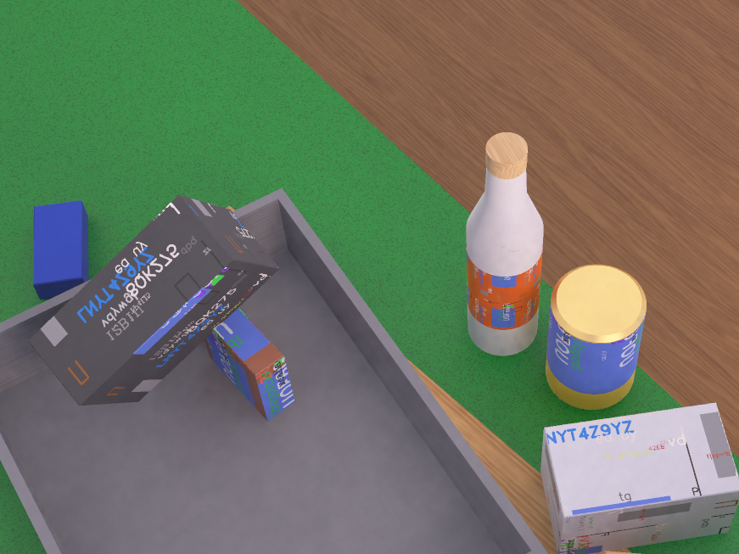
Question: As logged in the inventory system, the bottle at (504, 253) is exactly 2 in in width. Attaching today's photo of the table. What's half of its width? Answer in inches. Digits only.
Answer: 1

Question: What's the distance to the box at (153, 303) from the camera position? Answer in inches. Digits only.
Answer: 33.5

